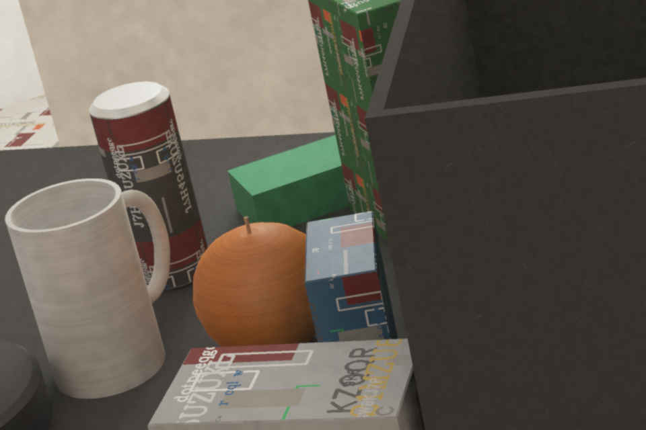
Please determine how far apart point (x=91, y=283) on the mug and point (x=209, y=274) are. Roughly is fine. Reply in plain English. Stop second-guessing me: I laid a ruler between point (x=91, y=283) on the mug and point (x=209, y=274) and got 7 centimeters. According to the information above, 7 centimeters.
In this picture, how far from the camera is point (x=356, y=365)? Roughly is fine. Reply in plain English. 78 centimeters from the camera.
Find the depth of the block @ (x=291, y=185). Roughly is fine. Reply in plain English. The depth is 111 centimeters.
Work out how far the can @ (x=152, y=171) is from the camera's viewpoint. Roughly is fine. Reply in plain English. The camera is 103 centimeters from the can @ (x=152, y=171).
